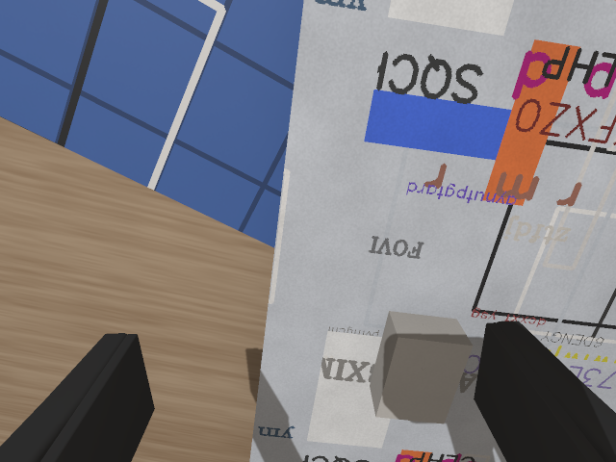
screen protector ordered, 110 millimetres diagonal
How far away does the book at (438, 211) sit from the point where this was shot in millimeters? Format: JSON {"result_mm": 125}
